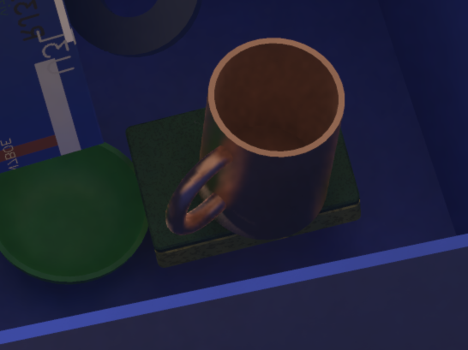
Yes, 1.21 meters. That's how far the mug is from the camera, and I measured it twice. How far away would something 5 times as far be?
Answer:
6.05 meters
